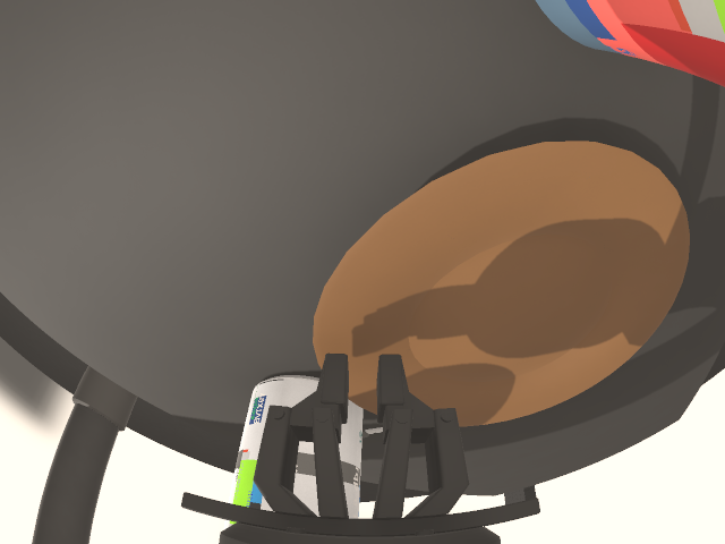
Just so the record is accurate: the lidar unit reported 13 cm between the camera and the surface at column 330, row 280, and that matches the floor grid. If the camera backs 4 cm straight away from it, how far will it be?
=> 17 cm
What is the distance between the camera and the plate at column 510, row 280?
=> Approx. 15 cm
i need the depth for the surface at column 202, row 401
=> Approx. 29 cm
